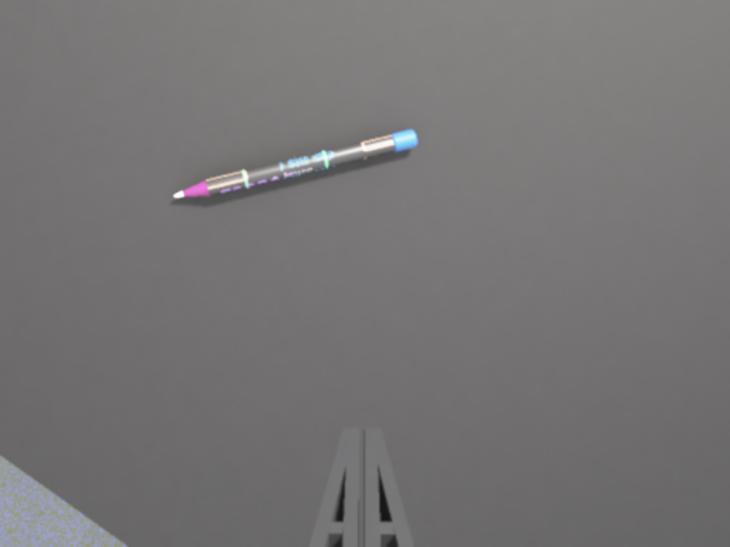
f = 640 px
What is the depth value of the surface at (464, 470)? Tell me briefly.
The camera is 47.9 centimeters from the surface at (464, 470).
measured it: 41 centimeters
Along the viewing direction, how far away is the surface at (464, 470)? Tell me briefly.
That's given as 41 centimeters.
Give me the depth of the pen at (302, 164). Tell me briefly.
The depth is 29.1 centimeters.
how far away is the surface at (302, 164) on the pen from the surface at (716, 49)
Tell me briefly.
Straight line: 22.2 centimeters.
